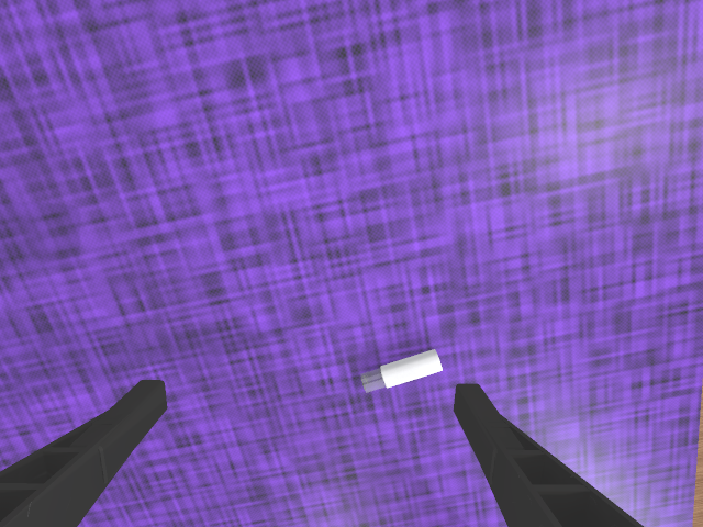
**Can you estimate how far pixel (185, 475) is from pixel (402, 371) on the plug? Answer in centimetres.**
19.5 cm

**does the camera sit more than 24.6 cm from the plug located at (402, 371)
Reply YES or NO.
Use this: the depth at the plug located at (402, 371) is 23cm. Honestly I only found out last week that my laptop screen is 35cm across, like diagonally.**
NO

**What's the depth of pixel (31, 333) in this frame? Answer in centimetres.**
23 cm

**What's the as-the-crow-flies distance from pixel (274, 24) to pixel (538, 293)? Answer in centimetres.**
24 cm

